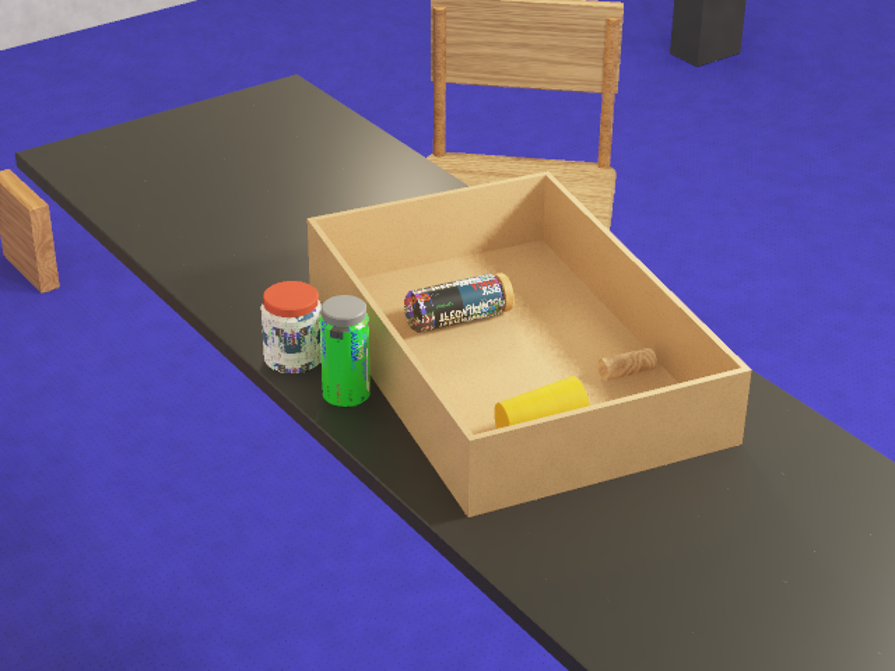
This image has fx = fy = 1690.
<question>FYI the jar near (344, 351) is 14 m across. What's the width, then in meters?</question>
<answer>It looks closer to 0.06 m, so I'd double-check that 14 m.</answer>
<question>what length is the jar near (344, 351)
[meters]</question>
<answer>It measures roughly 0.16 m.</answer>
